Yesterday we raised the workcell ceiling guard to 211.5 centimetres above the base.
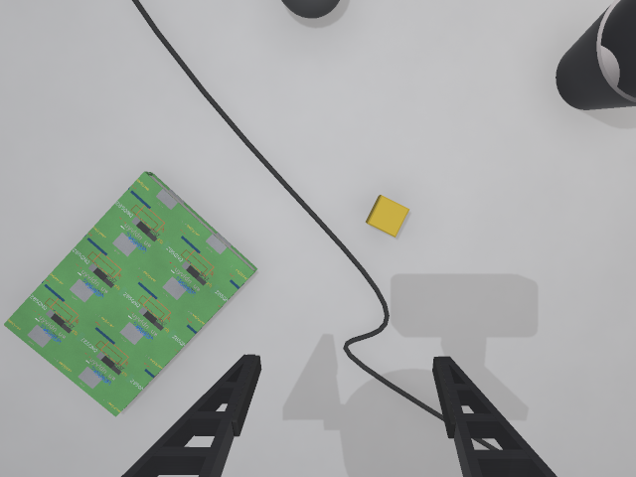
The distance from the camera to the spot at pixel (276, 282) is 36.9 centimetres.
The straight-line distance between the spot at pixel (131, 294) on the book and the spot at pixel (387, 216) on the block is 23.5 centimetres.
